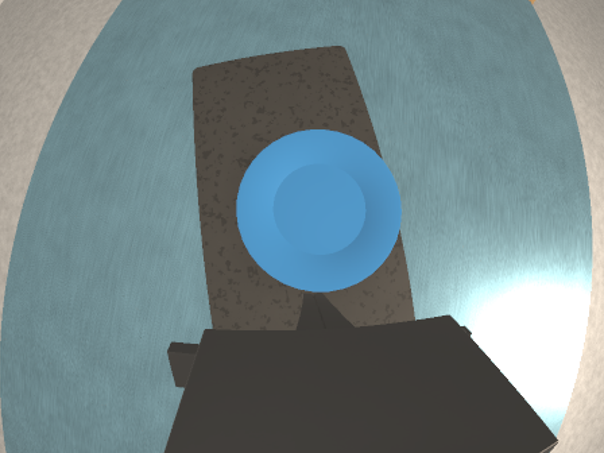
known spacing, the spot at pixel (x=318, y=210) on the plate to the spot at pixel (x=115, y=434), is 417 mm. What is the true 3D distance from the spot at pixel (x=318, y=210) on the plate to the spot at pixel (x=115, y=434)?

It's 417 mm, as stated.

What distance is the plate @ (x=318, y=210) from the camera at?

The camera is 341 mm from the plate @ (x=318, y=210).

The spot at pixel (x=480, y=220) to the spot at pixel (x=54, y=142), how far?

656 mm

